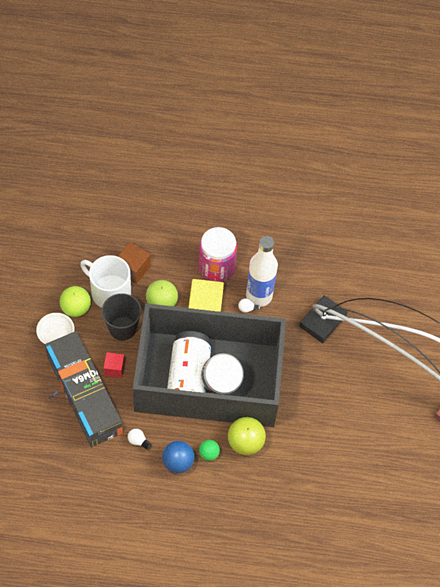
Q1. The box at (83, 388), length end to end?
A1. Estimated 0.24 metres.

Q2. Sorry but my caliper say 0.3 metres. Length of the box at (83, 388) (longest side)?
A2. I'll go with the given 0.3 metres.

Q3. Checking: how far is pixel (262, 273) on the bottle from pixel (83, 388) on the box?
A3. I get 0.56 metres.

